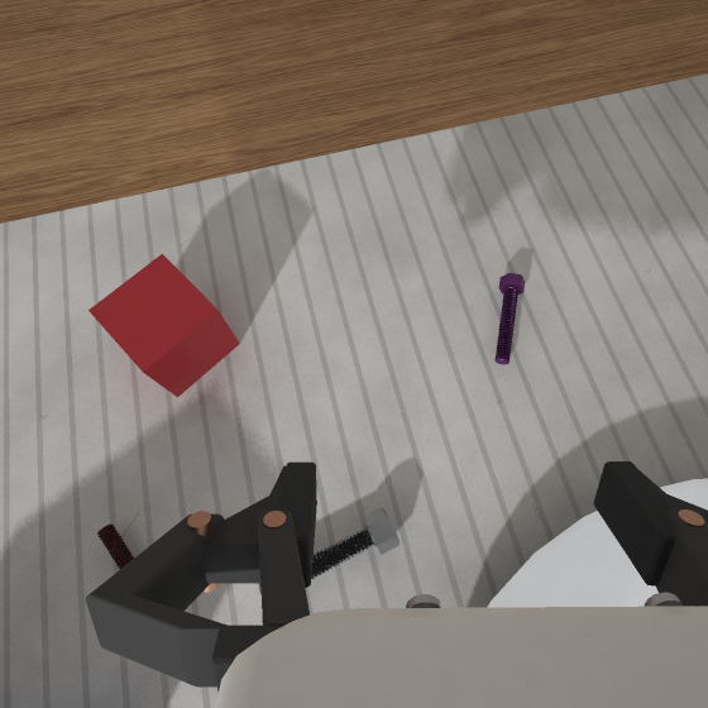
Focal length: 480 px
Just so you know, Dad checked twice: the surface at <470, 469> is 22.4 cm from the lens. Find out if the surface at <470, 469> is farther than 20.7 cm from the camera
yes

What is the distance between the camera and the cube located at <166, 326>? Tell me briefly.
Depth: 20.7 cm.

